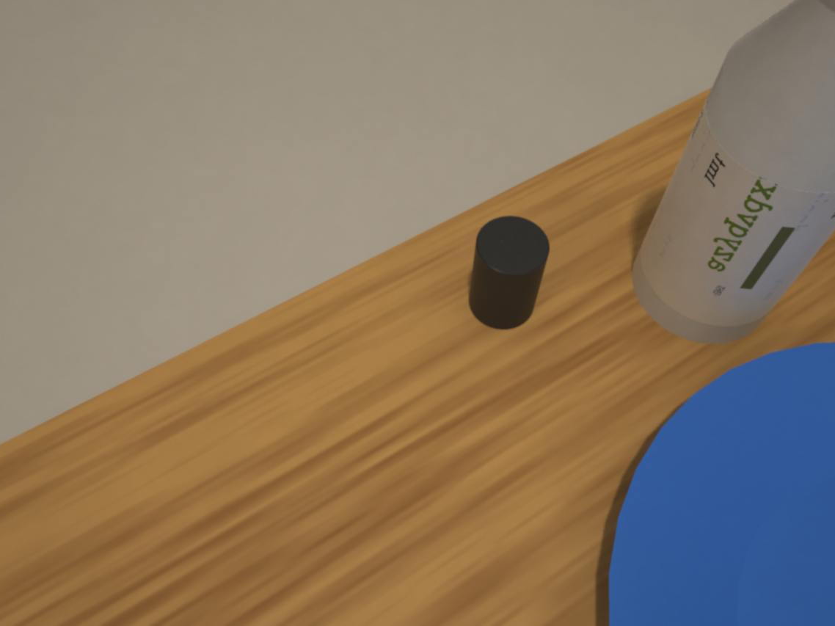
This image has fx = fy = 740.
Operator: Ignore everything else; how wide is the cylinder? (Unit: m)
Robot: 0.028 m
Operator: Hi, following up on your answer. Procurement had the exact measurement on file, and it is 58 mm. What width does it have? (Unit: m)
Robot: 0.058 m
